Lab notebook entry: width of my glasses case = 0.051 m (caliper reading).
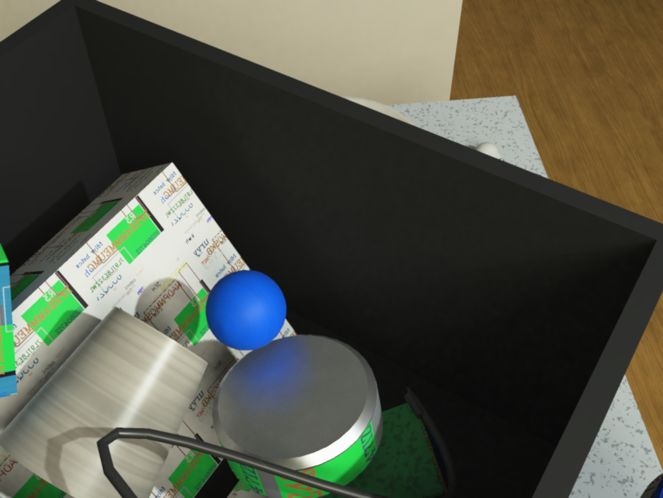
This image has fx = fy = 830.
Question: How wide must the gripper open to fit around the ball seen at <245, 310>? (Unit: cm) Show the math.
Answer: Distance ≈ 43.3 cm
Endpoints: (205, 310), (285, 310)
Apparent size = 285 − 205 = 80 px
Actual size = distance × apparent size / focal length = 43.3 × 80 / 830 = 4.2 cm
